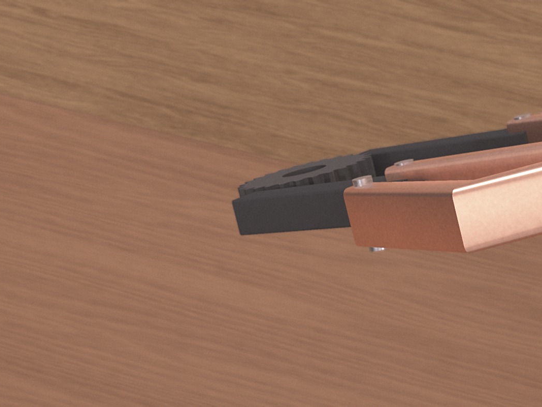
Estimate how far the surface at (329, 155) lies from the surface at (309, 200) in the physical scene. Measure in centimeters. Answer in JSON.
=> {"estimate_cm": 137.2}
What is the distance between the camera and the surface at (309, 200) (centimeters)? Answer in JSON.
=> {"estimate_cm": 35.3}
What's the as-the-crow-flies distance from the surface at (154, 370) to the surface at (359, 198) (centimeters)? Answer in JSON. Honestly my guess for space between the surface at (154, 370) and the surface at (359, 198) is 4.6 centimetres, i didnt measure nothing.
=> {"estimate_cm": 32.5}
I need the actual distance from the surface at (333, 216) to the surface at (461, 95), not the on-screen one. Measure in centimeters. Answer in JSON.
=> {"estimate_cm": 143.3}
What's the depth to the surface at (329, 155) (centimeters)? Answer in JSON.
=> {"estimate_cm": 172.3}
